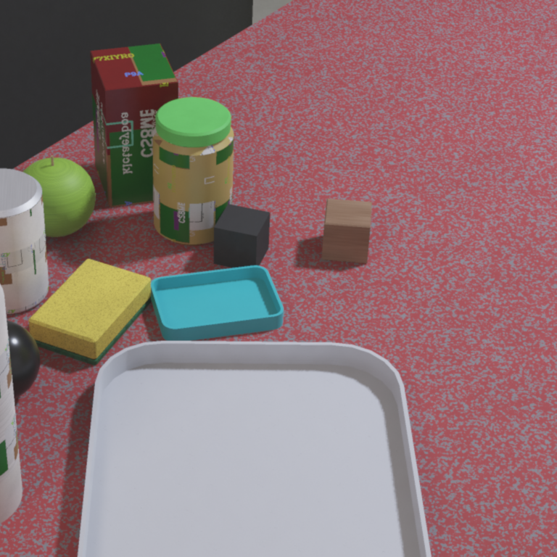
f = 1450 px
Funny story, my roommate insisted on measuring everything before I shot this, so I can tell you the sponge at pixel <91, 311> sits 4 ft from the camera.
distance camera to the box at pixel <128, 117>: 4.4 ft
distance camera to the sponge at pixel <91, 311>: 4 ft
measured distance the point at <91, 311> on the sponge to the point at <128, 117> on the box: 0.7 ft
